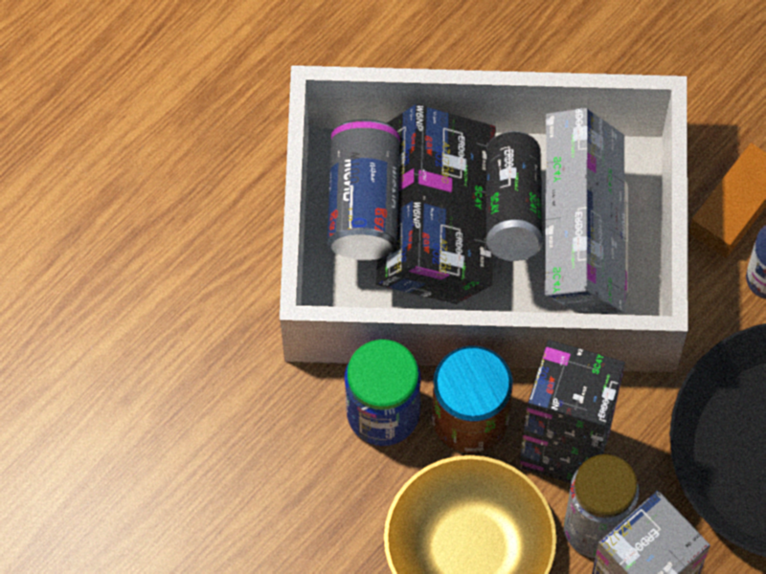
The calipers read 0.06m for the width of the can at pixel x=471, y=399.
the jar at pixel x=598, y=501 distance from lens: 2.27m
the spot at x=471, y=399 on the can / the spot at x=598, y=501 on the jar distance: 0.13m
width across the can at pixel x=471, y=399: 0.06m
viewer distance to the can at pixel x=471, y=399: 2.33m
